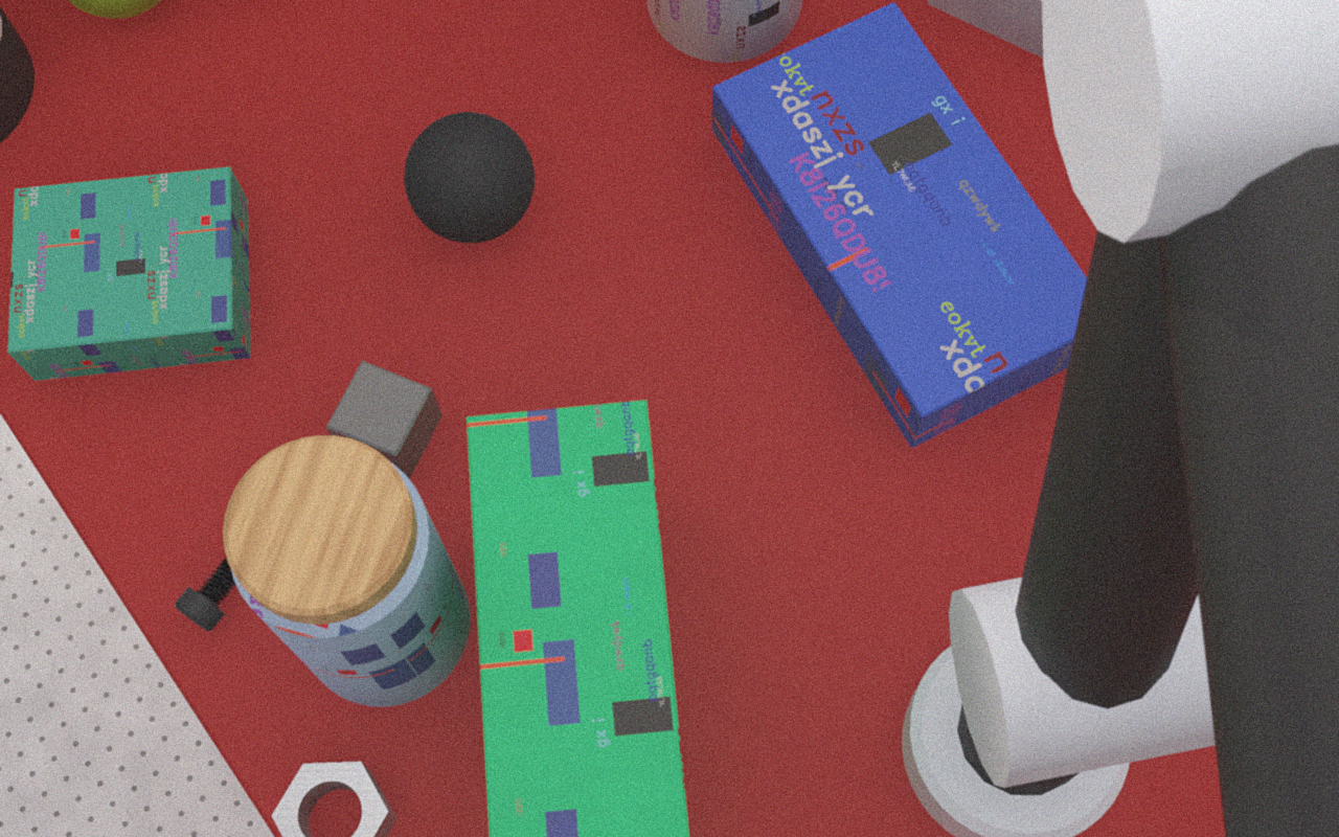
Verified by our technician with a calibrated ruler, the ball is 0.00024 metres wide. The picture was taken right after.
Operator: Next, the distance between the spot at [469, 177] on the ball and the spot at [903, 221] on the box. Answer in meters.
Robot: 0.184 metres
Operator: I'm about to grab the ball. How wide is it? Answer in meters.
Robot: Roughly 0.055 metres. The 0.00024 metres figure must have the wrong number or unit.
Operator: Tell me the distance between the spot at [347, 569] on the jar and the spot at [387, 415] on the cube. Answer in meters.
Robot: 0.144 metres
